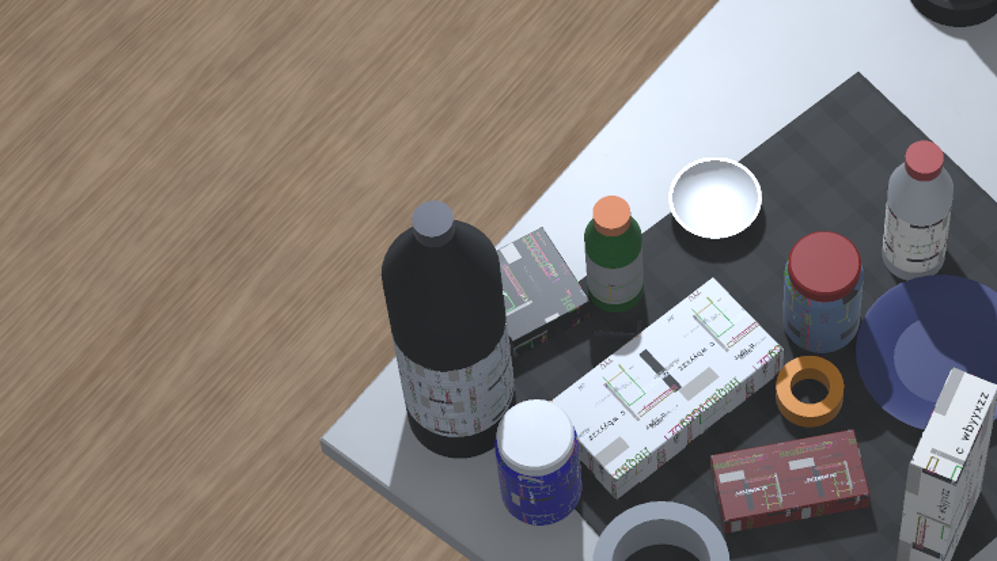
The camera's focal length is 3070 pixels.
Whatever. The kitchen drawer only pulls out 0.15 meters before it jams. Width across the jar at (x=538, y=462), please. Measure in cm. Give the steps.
Distance ≈ 234.1 cm
Edges: (497, 466), (578, 458)
Size in the image = √((578 − 497)² + (466 − 458)²) = 81 px
Actual size = distance × size in the image ÷ focal length = 234.1 × 81 ÷ 3070 = 6.2 cm
